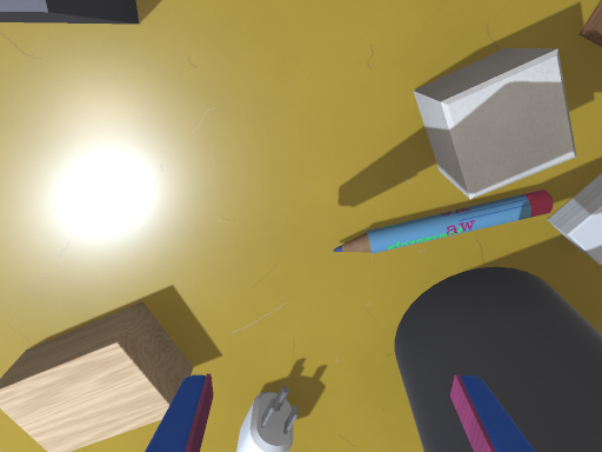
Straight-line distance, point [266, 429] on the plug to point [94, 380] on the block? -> 86 millimeters.
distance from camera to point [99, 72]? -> 155 millimeters.
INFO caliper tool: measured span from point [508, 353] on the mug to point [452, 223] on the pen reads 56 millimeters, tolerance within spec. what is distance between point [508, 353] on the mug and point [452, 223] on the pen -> 56 millimeters.
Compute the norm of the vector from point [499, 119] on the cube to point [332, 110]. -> 63 millimeters.
